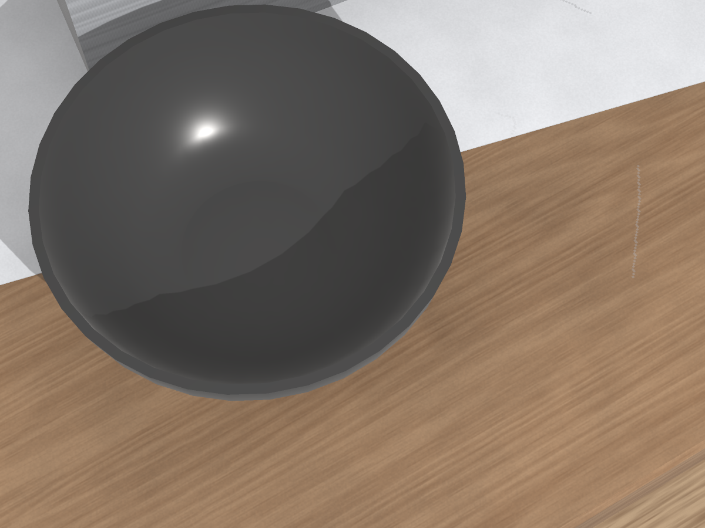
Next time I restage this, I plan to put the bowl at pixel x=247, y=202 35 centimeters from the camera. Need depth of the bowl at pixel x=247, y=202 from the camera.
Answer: about 44 centimeters
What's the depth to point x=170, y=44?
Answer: about 42 centimeters
